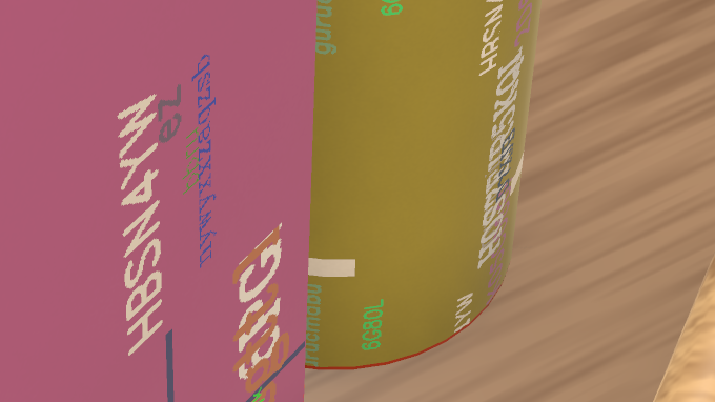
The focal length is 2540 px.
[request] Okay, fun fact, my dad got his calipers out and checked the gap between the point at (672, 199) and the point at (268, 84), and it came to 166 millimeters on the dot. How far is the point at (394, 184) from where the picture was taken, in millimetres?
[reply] about 452 millimeters
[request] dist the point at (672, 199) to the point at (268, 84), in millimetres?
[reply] 166 millimeters
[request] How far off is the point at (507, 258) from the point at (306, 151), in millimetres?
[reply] about 105 millimeters
